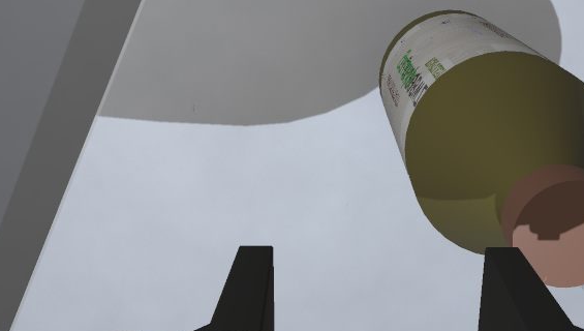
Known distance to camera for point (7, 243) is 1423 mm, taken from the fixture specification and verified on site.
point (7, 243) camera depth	1423 mm
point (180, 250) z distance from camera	464 mm
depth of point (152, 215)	458 mm
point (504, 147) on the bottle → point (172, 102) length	236 mm
